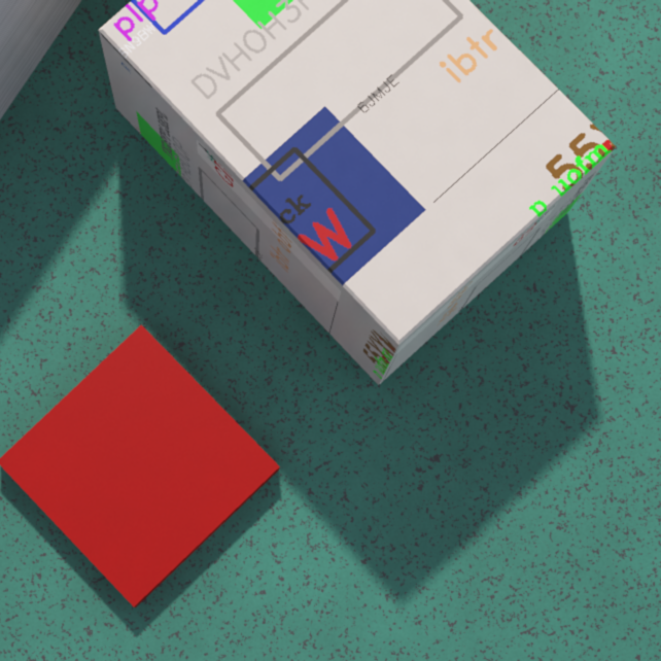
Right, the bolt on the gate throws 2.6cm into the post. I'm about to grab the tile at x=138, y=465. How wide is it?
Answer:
5.9cm
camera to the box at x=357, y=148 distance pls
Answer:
45.1cm
